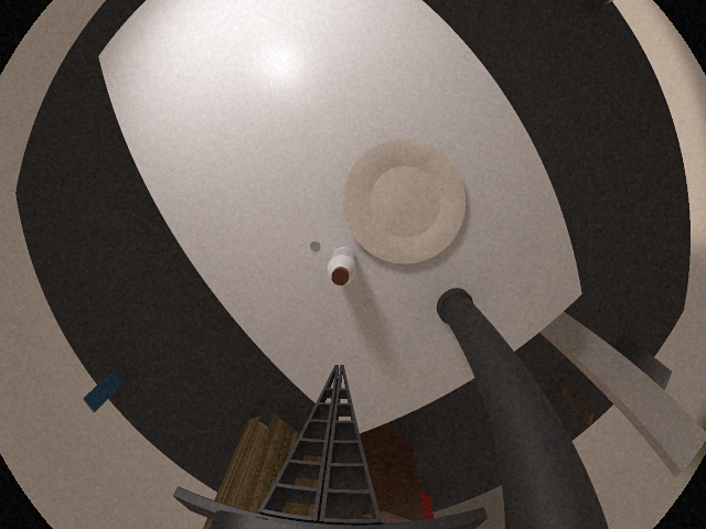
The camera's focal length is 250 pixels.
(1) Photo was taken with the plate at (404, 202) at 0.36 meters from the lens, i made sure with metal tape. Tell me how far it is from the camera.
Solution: 0.36 meters
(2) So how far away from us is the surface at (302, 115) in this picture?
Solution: 0.33 meters
